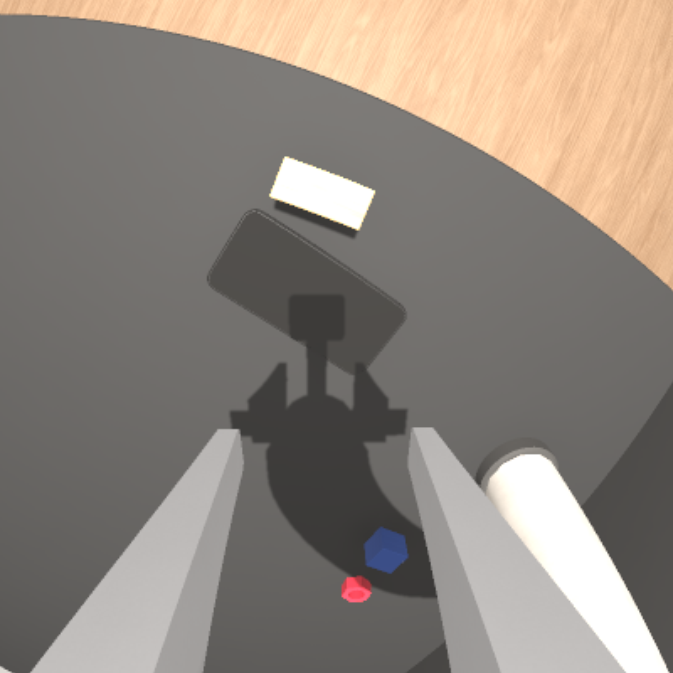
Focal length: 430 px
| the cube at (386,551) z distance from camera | 0.408 meters |
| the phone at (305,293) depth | 0.336 meters |
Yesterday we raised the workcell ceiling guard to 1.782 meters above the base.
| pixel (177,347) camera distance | 0.357 meters |
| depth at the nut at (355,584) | 0.457 meters |
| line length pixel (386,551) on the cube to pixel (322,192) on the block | 0.348 meters |
